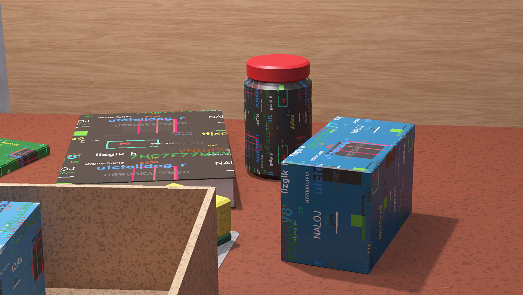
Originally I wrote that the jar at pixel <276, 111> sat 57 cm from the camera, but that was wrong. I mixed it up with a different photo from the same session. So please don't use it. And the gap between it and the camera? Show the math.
Physical size ~ 6.0 cm
Edges: (244, 116), (312, 116)
Apparent size = 312 - 244 = 68 px
Focal length ~ 930 px
Depth = focal length * physical size / apparent size = 930 * 6.0 / 68 = 82.1 cm
